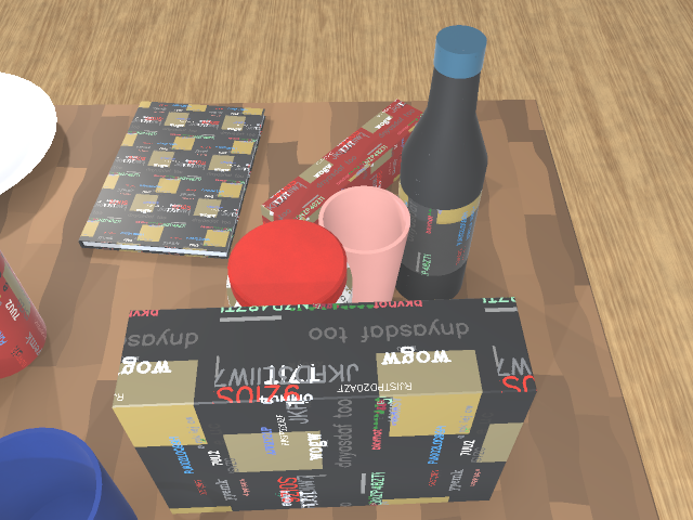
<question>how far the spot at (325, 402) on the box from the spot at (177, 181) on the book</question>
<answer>14.3 inches</answer>
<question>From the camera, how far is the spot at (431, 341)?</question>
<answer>14.6 inches</answer>
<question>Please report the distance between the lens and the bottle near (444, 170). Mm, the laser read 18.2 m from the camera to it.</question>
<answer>That 18.2 m doesn't fit this picture. I'd estimate 18.2 inches.</answer>
